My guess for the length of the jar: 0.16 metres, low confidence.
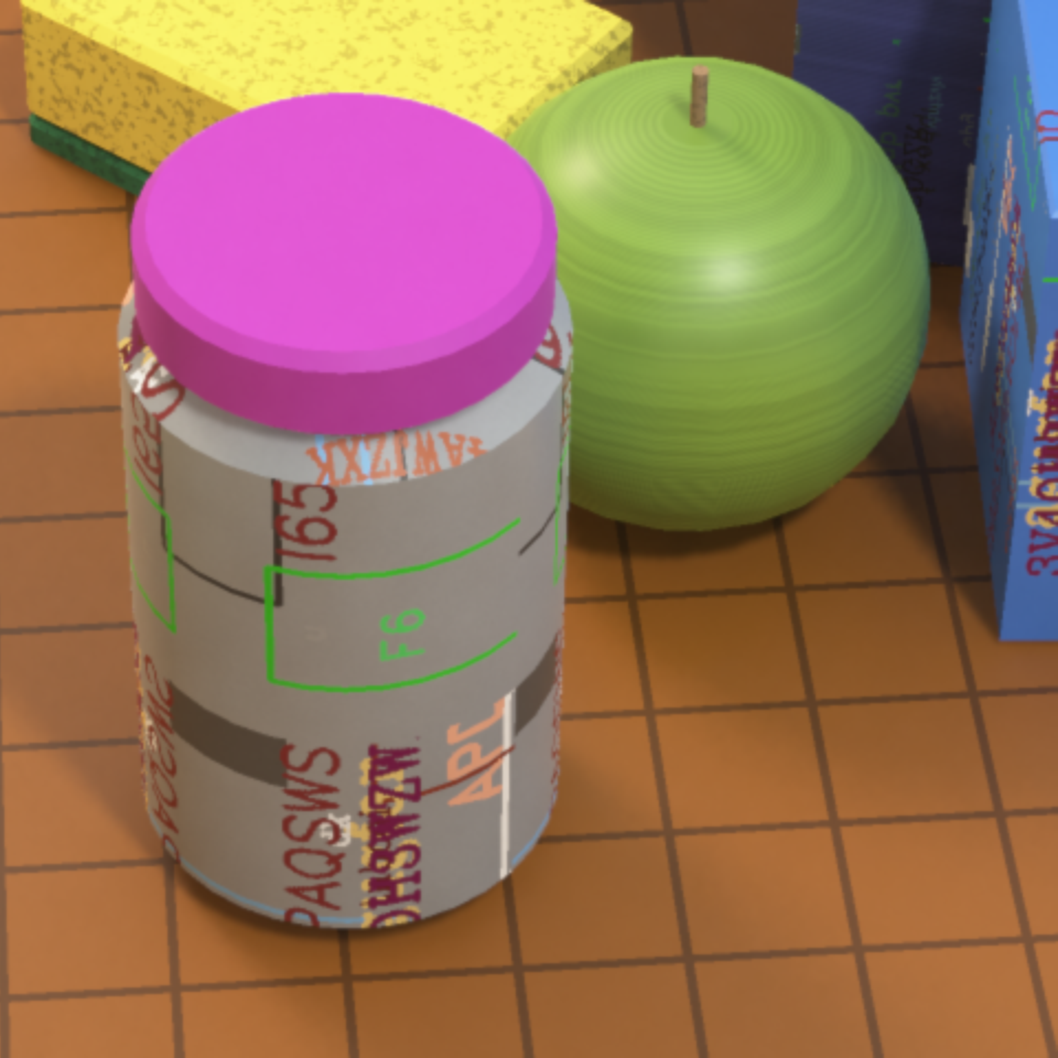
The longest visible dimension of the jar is 0.123 metres.
